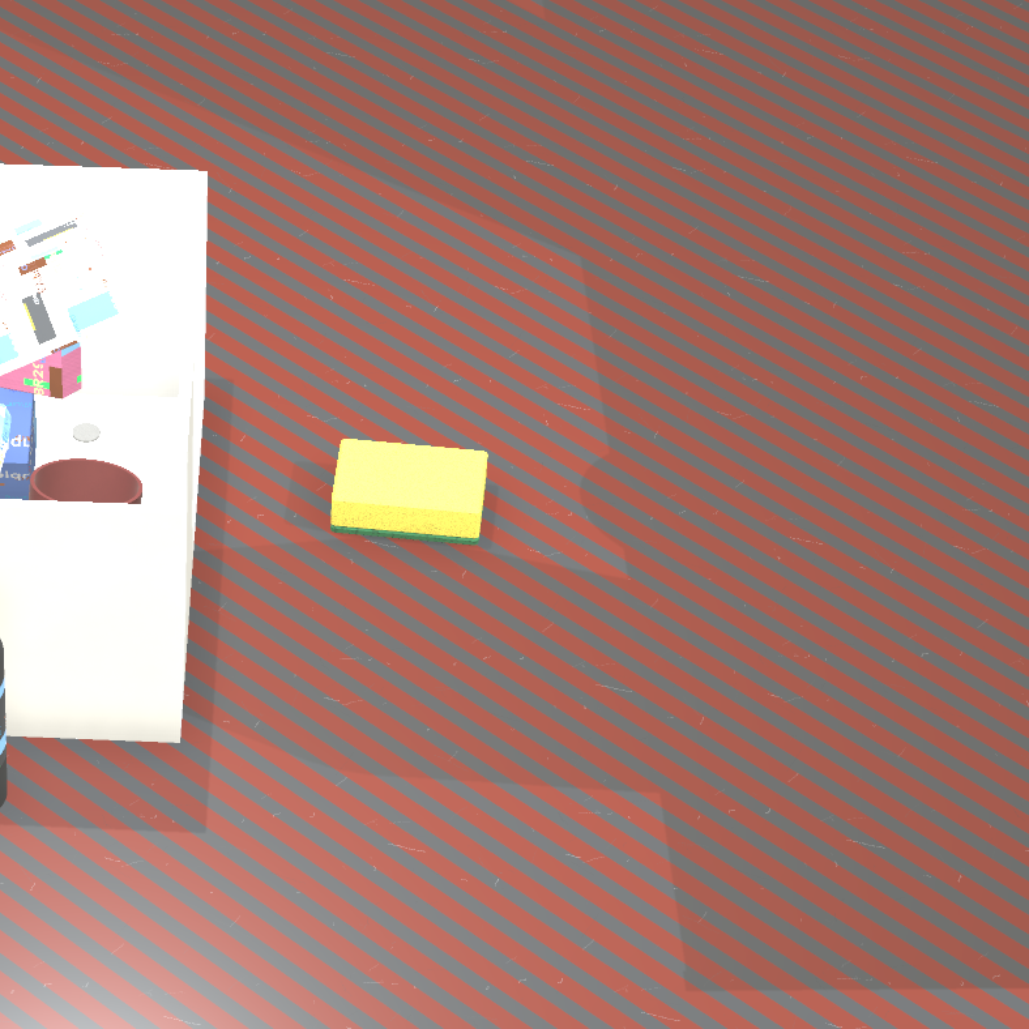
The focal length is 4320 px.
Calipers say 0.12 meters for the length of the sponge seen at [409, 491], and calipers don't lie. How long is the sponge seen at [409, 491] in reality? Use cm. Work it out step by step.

Real size ≈ 12.0 cm (your figure)
No estimate is needed, so the answer is 12.0 cm.
